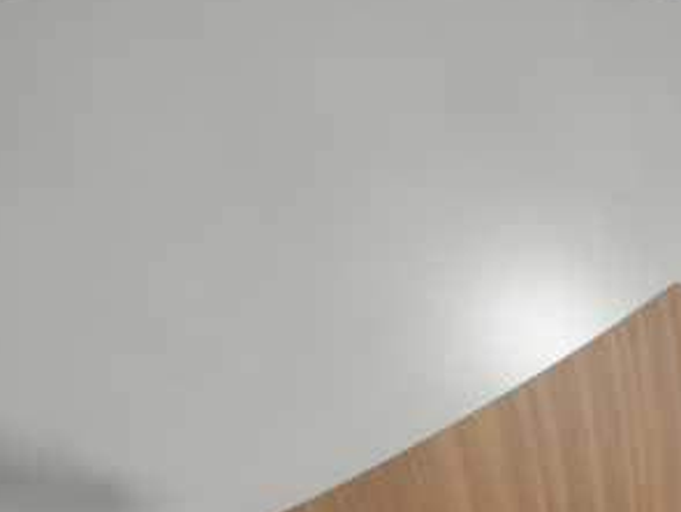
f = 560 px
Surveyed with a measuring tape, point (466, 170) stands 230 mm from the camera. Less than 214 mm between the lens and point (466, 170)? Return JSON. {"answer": false}
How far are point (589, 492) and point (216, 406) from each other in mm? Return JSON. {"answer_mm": 203}
